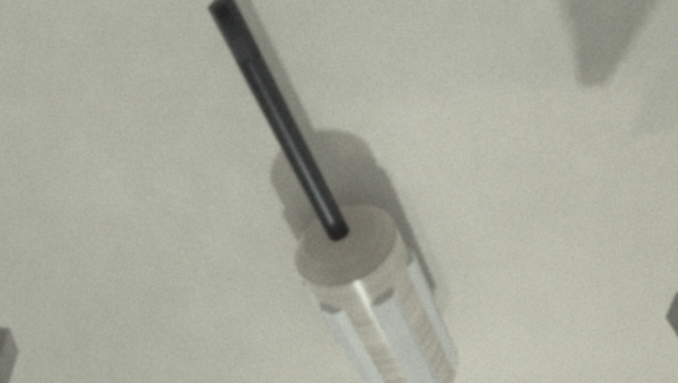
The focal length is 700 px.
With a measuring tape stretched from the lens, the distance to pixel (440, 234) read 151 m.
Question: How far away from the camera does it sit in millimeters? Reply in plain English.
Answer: I think there's been a mix-up: it looks like 151 mm, not 151 m.

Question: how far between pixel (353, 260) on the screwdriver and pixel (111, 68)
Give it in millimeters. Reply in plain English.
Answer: It comes to 55 mm.

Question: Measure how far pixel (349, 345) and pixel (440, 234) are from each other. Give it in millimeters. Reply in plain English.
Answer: About 31 mm, straight-line.

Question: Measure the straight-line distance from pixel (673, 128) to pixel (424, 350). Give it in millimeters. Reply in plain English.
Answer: Around 64 mm.

